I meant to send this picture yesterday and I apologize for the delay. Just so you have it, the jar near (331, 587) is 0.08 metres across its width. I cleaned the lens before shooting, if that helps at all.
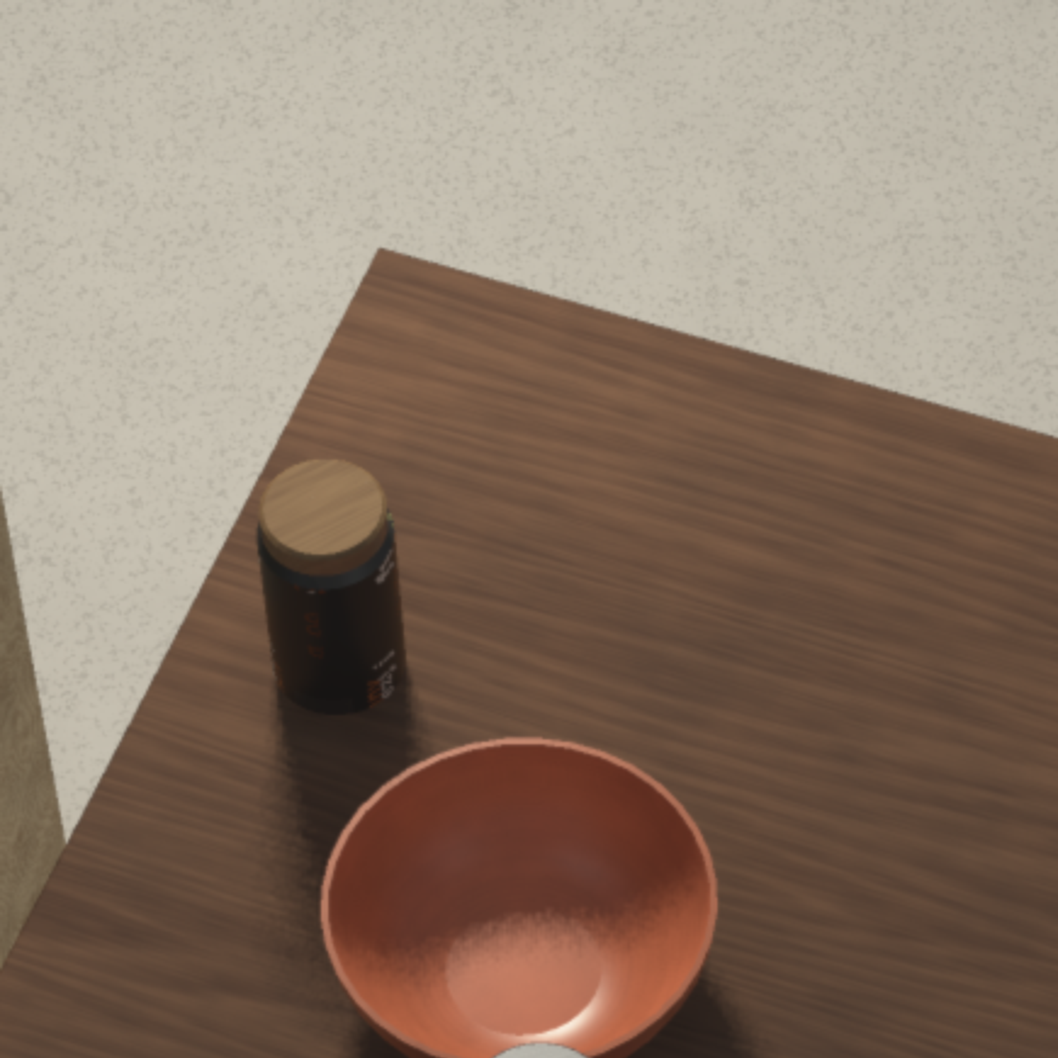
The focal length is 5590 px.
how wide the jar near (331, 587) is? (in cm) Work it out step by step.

True size = 8.0 cm (as stated)
There's nothing to calculate: the width is 8.0 cm.
